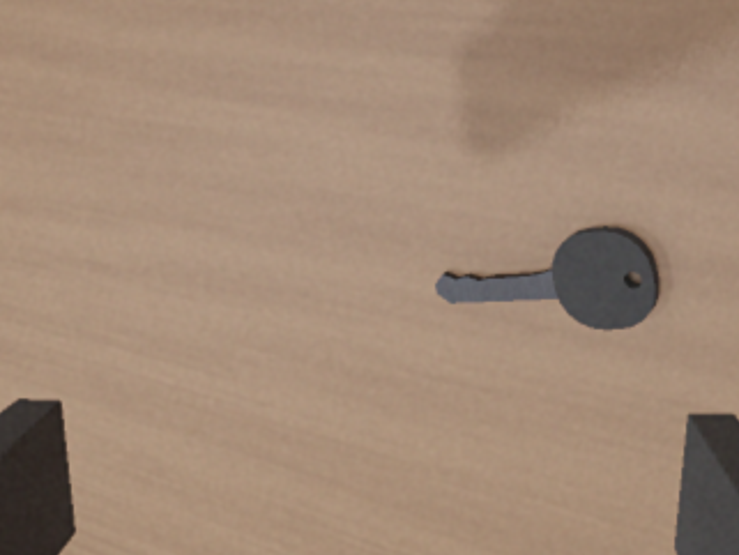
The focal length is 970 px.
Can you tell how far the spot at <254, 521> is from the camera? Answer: 32.5 centimeters.
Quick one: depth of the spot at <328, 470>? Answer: 29.5 centimeters.
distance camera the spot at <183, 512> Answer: 34.6 centimeters.
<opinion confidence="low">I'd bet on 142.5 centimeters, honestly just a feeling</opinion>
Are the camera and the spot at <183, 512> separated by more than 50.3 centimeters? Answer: No.
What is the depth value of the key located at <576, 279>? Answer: 21.8 centimeters.
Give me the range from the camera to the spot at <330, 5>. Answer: 22.9 centimeters.
